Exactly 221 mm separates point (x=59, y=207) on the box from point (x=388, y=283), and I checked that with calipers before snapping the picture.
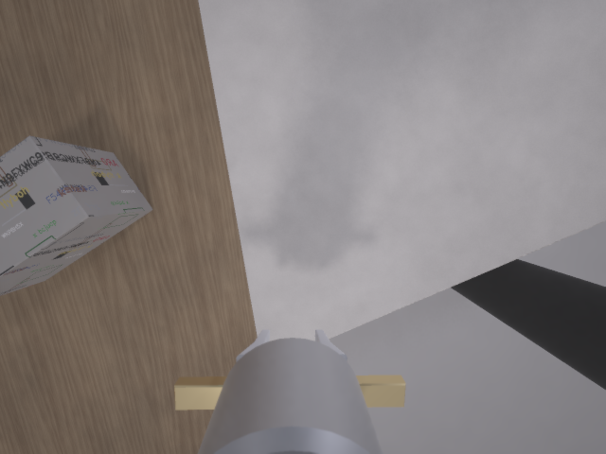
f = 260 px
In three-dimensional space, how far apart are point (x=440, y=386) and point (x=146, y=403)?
around 1096 mm
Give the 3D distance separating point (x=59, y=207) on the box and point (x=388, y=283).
221 mm
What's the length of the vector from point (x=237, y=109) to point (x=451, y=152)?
around 164 mm
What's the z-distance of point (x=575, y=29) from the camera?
around 180 mm
